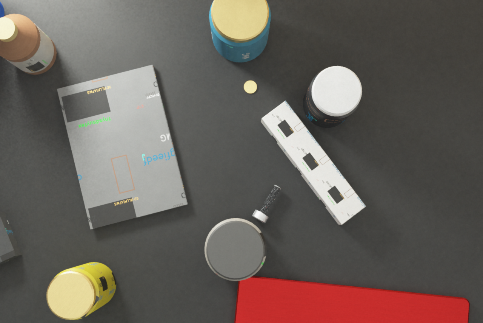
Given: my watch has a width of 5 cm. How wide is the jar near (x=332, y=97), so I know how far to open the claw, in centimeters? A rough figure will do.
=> About 7 cm.
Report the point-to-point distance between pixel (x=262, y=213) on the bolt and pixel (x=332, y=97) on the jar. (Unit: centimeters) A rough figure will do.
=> Just about 21 cm.
